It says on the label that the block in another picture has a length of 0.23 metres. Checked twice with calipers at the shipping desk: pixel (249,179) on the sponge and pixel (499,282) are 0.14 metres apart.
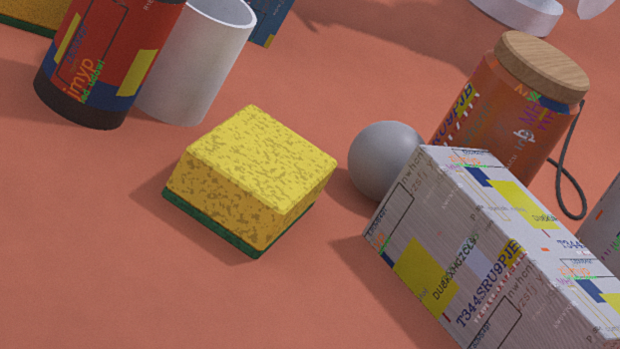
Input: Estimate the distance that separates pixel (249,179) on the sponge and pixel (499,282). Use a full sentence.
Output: As the crow flies, pixel (249,179) on the sponge to pixel (499,282) is 0.14 metres.
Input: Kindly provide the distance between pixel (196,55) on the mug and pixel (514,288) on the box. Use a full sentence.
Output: A string stretched from pixel (196,55) on the mug to pixel (514,288) on the box would measure 0.21 metres.
